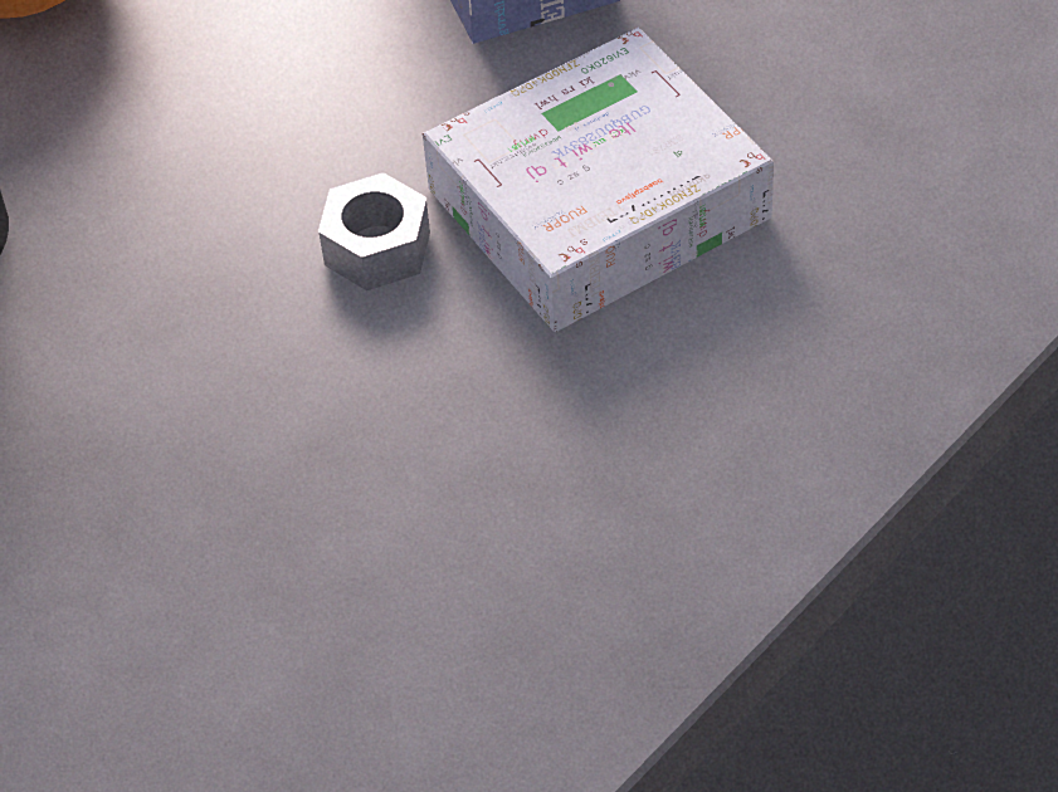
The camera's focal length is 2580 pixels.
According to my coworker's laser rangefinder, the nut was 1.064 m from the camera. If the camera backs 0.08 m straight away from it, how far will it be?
1.144 m
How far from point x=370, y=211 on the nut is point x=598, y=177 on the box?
~0.099 m
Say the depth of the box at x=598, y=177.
~1.036 m
